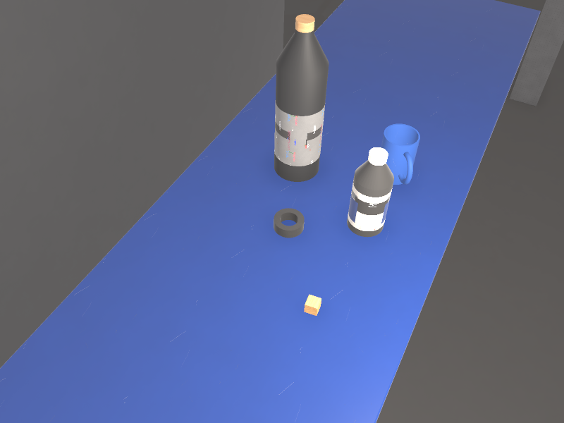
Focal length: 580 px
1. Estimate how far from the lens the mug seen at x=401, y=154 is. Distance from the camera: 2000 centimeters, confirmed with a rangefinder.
I think there's been a mix-up: it looks like 104.8 centimeters, not 2000 centimeters.
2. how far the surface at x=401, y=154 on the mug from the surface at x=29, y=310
89.3 centimeters
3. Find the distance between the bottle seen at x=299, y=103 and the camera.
97.1 centimeters
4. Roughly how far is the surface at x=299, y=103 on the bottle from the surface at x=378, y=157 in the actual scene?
16.8 centimeters
